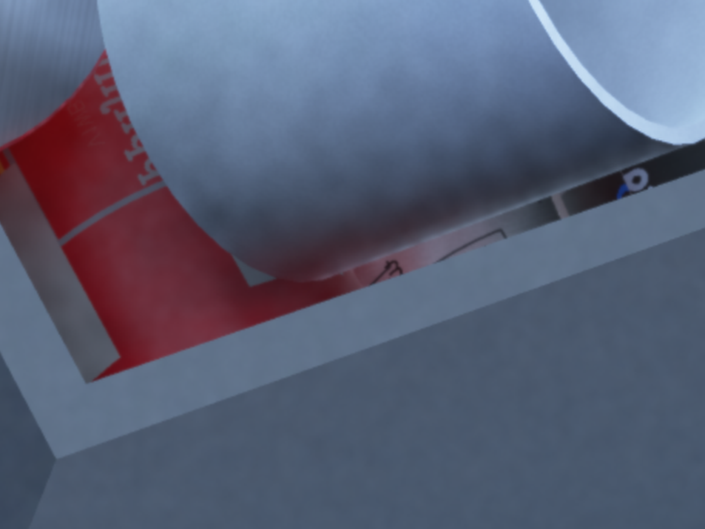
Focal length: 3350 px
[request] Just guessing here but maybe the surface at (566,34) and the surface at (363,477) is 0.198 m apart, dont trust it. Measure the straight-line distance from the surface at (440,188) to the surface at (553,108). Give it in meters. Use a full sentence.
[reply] As the crow flies, the surface at (440,188) to the surface at (553,108) is 0.03 m.
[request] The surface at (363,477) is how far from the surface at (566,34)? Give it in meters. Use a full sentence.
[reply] Taking depth into account, the surface at (566,34) and the surface at (363,477) are 0.155 m apart.
